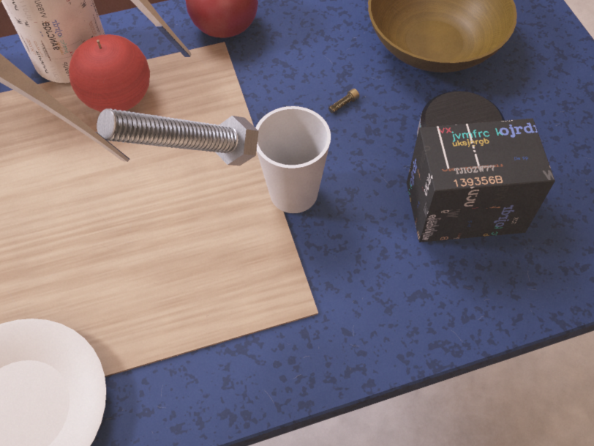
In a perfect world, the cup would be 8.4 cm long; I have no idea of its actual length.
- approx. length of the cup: 10.2 cm
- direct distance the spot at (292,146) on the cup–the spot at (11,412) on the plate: 33.4 cm
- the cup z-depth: 63.8 cm
